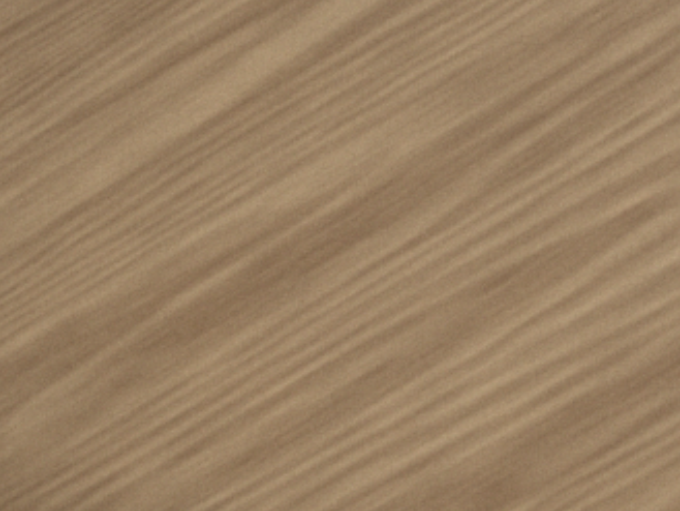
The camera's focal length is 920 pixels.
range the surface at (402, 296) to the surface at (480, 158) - 3.4cm.
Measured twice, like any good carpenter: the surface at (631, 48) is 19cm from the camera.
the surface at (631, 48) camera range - 19cm.
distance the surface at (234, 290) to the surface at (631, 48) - 9.8cm.
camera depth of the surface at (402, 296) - 18cm.
